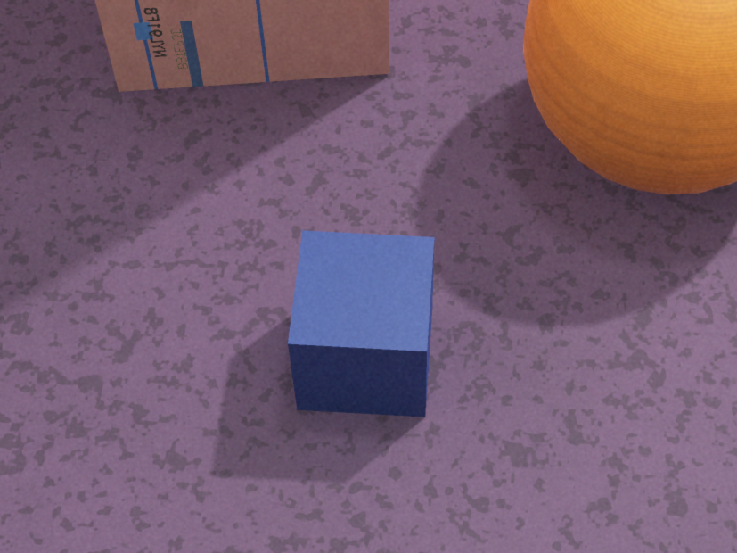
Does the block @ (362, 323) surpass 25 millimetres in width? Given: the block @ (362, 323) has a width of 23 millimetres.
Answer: no
